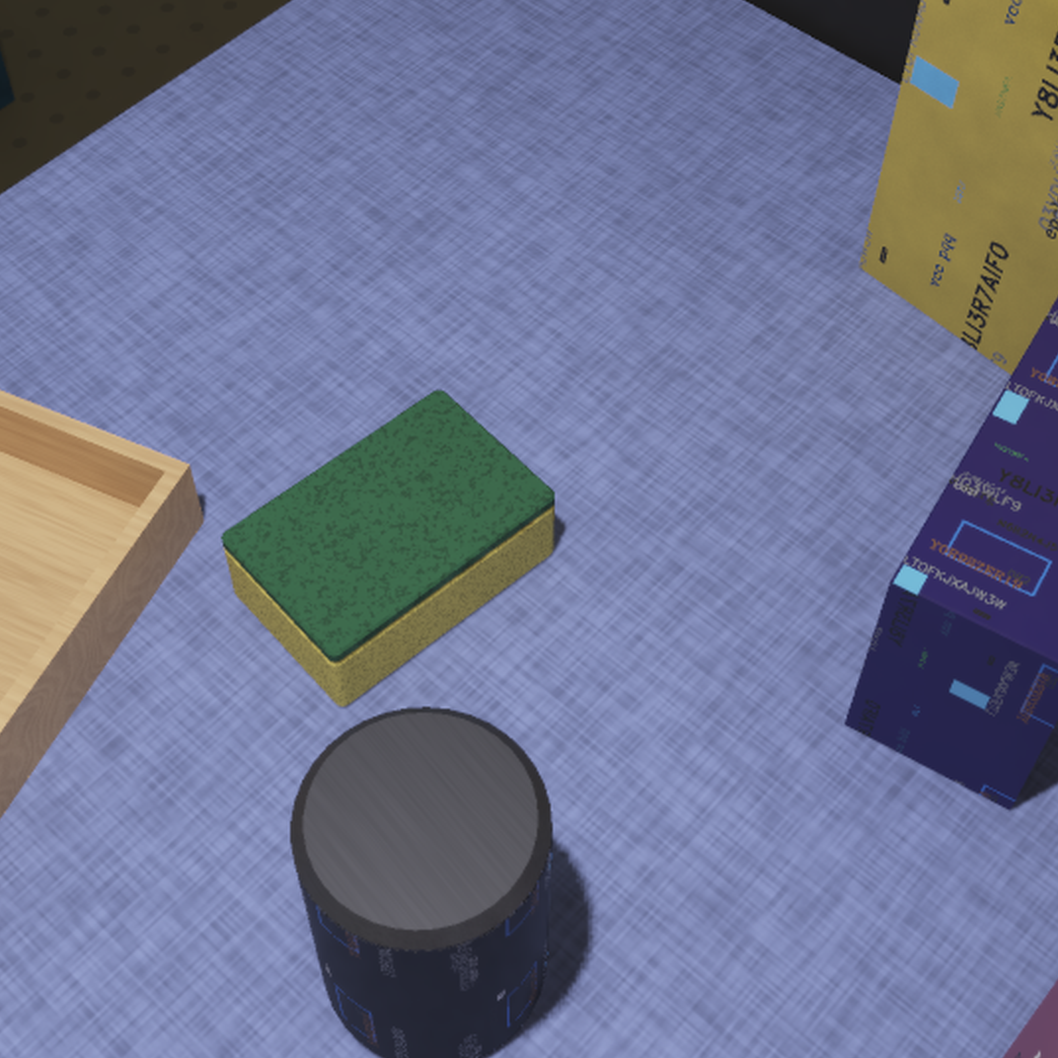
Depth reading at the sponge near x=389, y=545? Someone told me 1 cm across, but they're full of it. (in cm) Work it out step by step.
Real size ≈ 7.5 cm
Endpoints: (333, 460), (454, 624)
Size in the image = sqrt((454 - 333)^2 + (624 - 460)^2) = 204 px
Focal length ≈ 1750 px
Depth = focal length * real size / size in the image = 1750 * 7.5 / 204 = 64.3 cm
